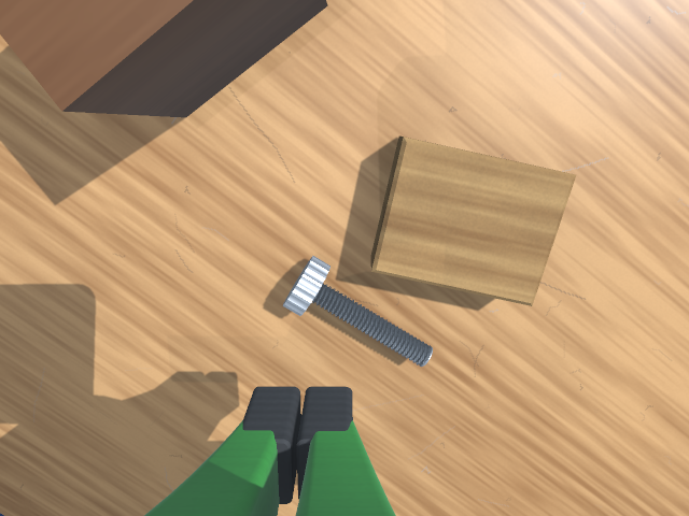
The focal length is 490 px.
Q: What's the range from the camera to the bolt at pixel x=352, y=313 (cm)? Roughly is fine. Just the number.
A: 16
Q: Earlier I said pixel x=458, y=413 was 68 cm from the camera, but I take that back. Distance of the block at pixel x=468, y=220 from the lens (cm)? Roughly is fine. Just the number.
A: 14
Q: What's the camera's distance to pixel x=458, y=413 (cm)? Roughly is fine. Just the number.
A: 18
